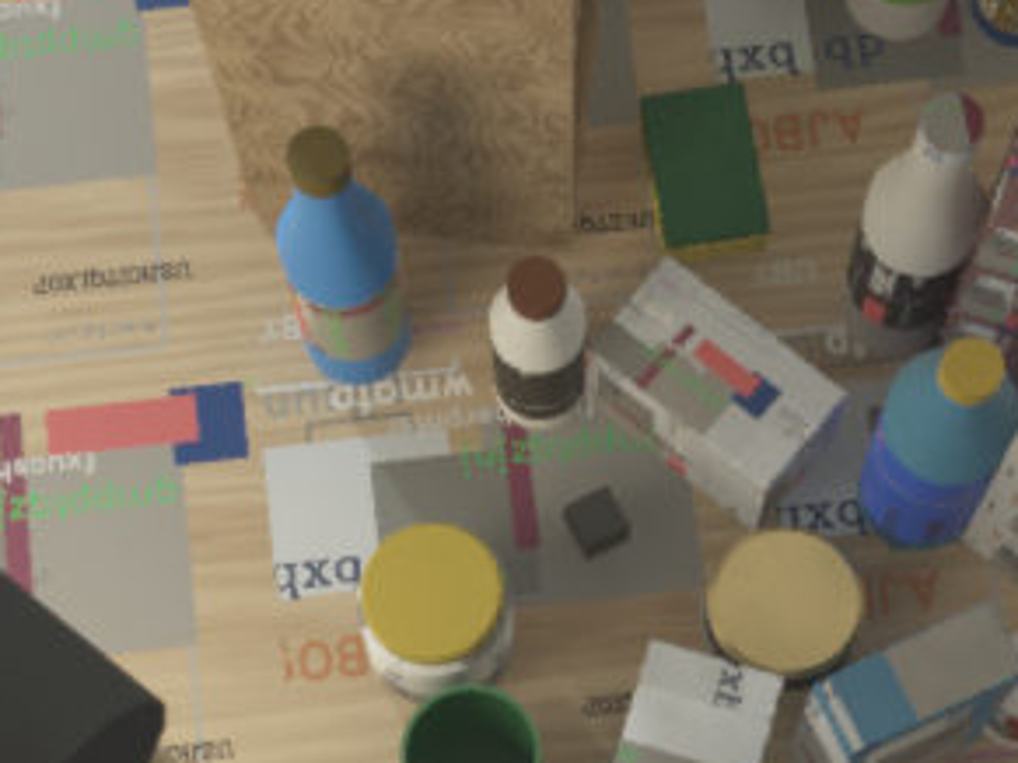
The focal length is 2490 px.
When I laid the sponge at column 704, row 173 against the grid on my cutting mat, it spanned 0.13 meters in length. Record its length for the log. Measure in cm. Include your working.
Actual size = 13.0 cm (from the question)
So the length is 13.0 cm.
